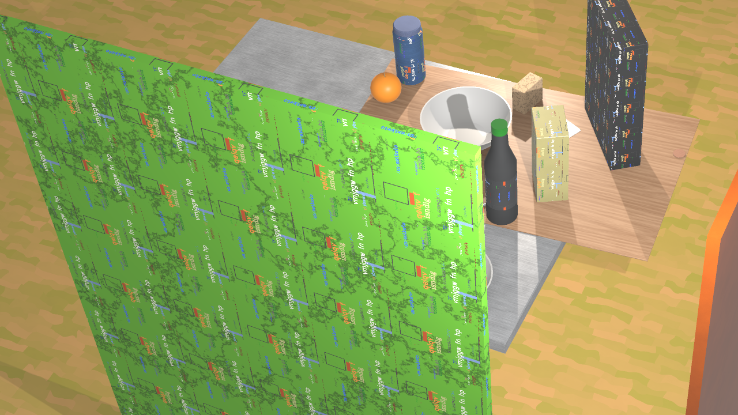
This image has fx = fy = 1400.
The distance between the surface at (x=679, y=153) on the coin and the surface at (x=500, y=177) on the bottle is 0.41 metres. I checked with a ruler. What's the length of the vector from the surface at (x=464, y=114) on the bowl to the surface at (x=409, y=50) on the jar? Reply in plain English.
It comes to 0.18 metres.
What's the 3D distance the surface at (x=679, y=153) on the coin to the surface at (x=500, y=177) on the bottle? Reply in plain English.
0.41 metres, as you mentioned.
